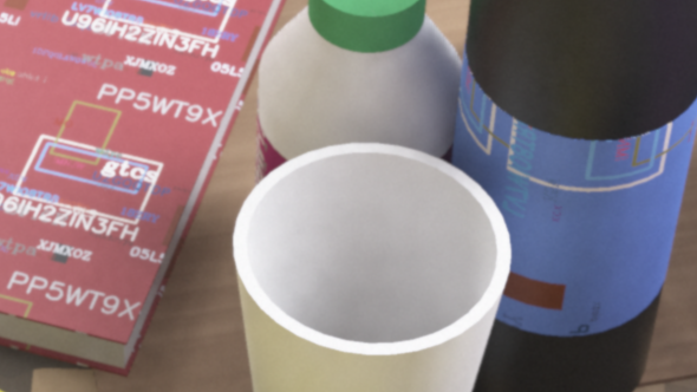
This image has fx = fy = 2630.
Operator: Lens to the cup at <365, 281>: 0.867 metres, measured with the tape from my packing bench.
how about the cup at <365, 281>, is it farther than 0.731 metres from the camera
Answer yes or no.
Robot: Yes.
